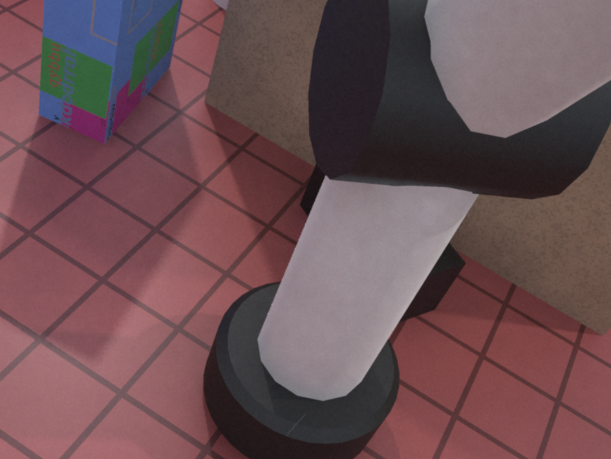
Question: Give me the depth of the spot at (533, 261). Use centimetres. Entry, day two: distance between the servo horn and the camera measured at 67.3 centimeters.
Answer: 42.1

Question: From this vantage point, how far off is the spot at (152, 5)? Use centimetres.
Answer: 39.9

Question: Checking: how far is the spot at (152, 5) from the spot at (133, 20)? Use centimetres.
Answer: 2.3

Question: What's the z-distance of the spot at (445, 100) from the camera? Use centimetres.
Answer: 19.4

